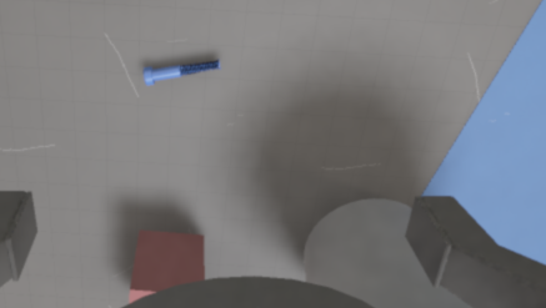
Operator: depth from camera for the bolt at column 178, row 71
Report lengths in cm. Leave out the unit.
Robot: 23.5
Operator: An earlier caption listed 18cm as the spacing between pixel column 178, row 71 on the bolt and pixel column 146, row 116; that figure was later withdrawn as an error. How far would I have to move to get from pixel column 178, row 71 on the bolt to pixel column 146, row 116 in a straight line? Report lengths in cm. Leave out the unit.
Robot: 2.8
